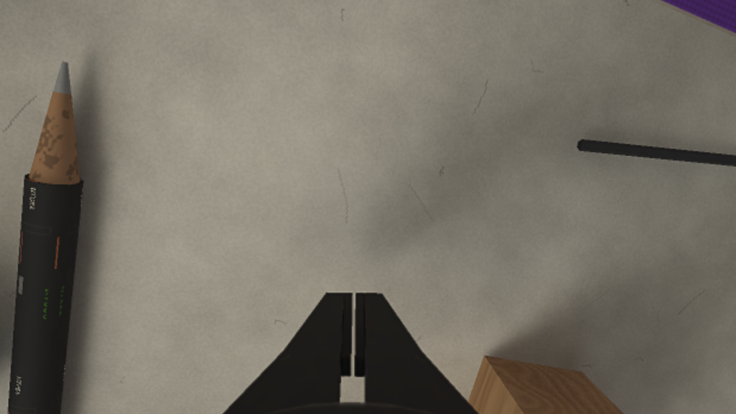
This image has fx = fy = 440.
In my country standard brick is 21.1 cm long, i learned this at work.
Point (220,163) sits 13.1 cm from the camera.
